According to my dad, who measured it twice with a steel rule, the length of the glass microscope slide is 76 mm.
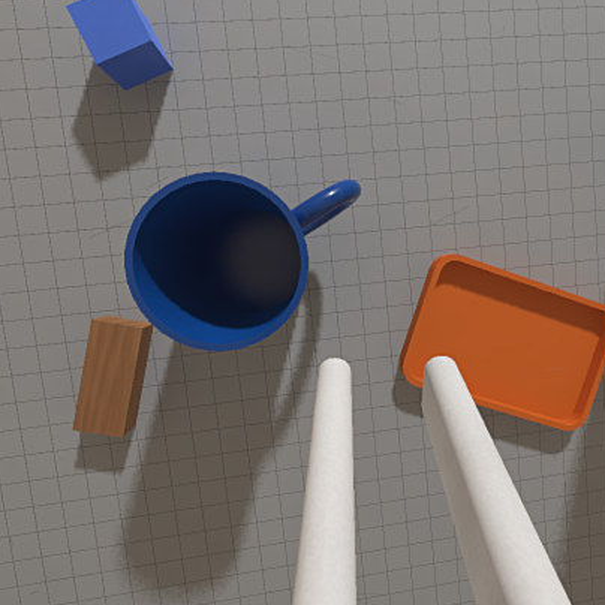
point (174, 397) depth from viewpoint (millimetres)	255
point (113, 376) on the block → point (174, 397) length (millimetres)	38
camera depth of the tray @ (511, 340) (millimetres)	241
